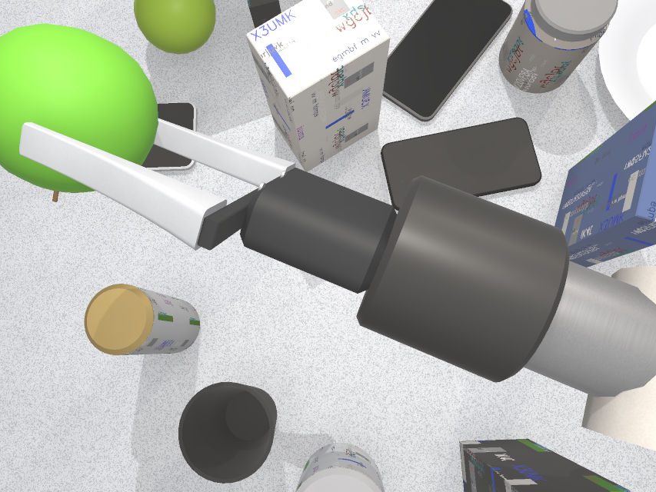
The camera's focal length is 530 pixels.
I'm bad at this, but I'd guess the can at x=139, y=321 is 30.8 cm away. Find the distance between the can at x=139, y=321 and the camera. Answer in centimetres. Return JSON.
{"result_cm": 38.3}
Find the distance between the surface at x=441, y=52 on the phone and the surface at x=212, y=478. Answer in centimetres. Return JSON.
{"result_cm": 45.6}
